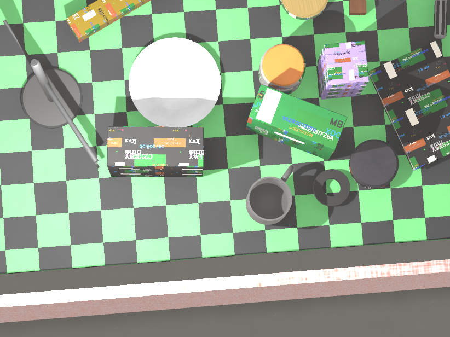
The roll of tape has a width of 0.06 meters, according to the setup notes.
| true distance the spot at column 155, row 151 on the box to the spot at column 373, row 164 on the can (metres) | 0.39 |
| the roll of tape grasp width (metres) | 0.06 |
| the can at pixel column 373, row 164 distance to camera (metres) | 3.71 |
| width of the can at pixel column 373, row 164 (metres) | 0.08 |
